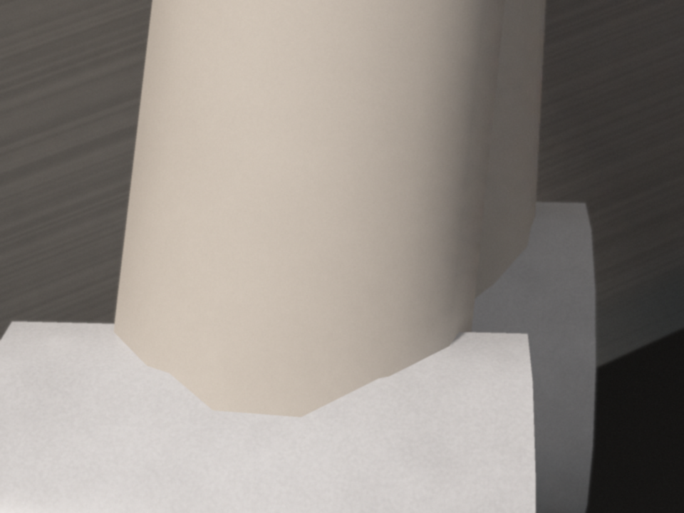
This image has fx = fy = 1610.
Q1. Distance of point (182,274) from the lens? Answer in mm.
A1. 313 mm or so.

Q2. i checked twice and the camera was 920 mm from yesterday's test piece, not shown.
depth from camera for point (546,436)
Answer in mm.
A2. The depth is 439 mm.

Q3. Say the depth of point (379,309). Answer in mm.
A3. 310 mm, roughly.

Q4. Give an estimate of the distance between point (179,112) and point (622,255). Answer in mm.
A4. Straight line: 415 mm.

